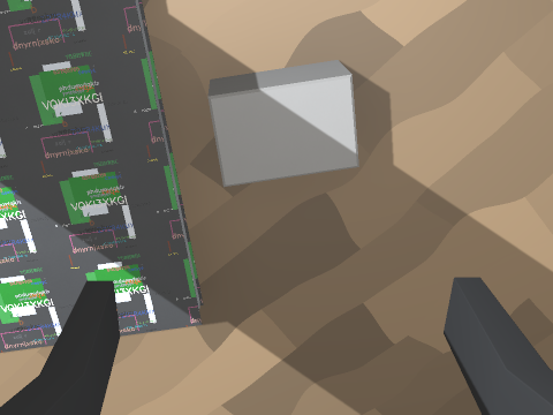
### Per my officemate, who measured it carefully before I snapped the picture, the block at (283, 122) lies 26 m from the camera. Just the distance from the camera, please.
That 26 m doesn't fit this picture. I'd estimate 26 cm.

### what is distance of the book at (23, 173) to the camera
27.8 cm

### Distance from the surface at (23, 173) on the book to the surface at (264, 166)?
11.3 cm

